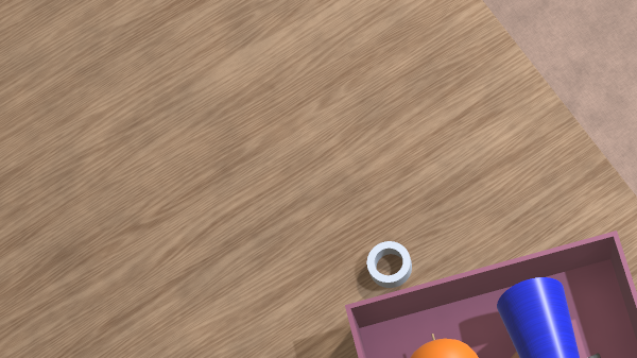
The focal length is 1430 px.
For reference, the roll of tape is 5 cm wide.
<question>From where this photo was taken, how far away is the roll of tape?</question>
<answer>165 cm</answer>
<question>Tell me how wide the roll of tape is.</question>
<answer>5 cm</answer>
